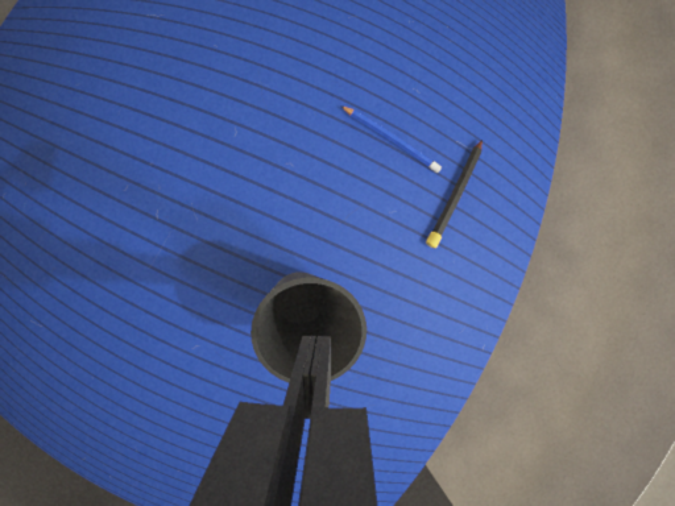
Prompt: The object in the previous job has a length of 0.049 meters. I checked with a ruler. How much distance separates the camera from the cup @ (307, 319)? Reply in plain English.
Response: About 0.238 meters from the camera.

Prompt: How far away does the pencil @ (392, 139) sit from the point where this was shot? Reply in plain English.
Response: It's 0.236 meters away.

